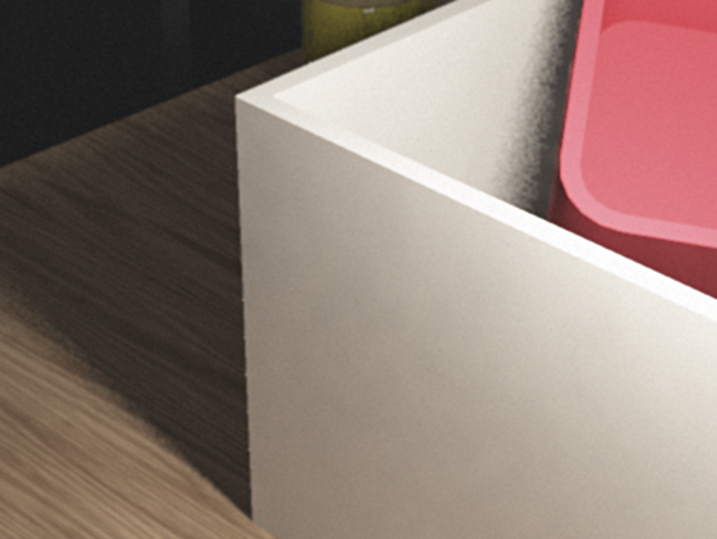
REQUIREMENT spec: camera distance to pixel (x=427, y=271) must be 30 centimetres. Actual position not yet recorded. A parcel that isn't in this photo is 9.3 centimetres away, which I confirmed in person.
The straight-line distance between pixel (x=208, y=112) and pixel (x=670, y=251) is 59 centimetres.
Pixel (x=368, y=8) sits 159 centimetres from the camera.
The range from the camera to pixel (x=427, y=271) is 119 centimetres.
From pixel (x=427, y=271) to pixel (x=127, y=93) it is 247 centimetres.
